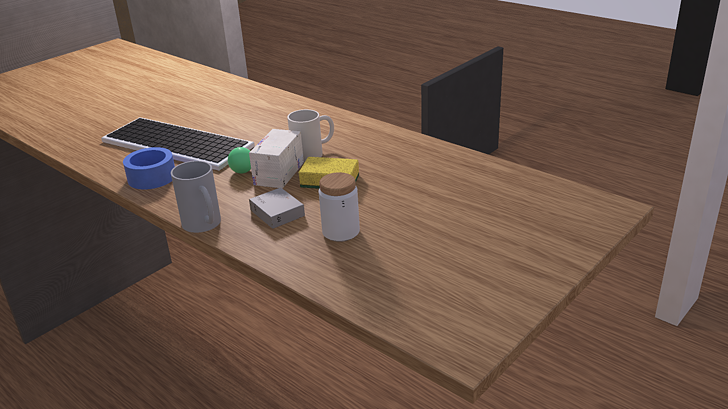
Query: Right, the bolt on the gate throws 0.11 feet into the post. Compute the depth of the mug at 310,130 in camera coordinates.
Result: 5.1 feet
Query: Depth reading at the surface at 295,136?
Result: 5 feet
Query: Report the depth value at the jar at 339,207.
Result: 4.1 feet
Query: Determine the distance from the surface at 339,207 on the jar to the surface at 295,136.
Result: 1 foot
